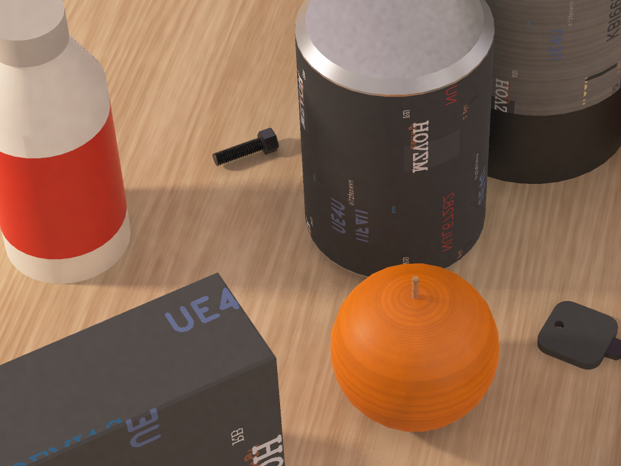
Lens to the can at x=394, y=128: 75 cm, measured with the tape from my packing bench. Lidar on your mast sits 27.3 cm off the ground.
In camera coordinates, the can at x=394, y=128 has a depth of 75 cm.
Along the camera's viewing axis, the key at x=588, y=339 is 79.5 cm out.
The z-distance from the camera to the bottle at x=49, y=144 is 76.8 cm.
